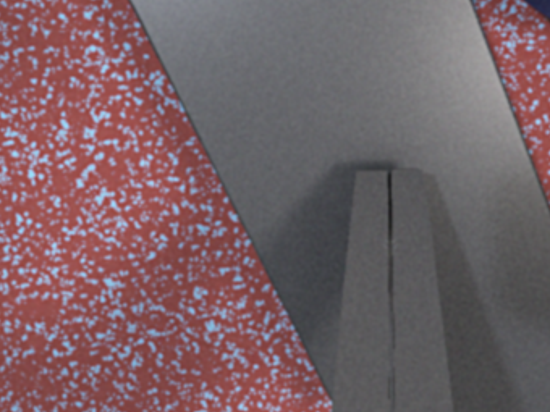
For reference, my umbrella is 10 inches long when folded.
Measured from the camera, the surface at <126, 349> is 8 inches away.
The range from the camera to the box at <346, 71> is 5 inches.
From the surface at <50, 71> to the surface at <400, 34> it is 5 inches.
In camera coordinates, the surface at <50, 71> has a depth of 7 inches.
